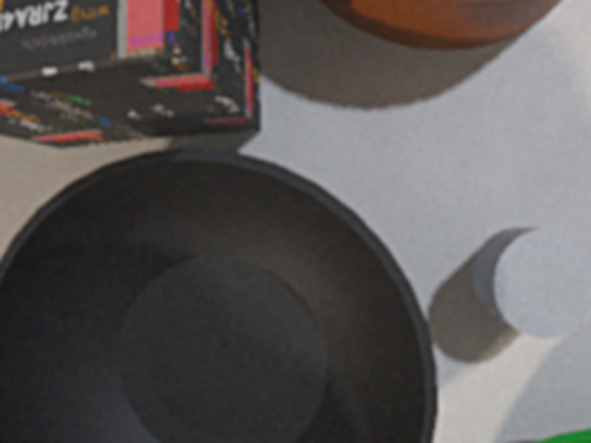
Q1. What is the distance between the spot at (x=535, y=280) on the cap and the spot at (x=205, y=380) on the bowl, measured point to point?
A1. 4 in.

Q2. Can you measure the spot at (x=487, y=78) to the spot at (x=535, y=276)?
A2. 2.6 in.

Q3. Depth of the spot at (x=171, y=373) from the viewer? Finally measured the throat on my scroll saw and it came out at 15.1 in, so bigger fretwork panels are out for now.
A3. 7.6 in.

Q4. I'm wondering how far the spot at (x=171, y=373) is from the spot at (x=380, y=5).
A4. 4.8 in.

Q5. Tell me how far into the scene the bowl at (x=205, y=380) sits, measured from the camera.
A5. 7.6 in.

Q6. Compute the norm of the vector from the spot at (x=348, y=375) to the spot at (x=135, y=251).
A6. 2.8 in.

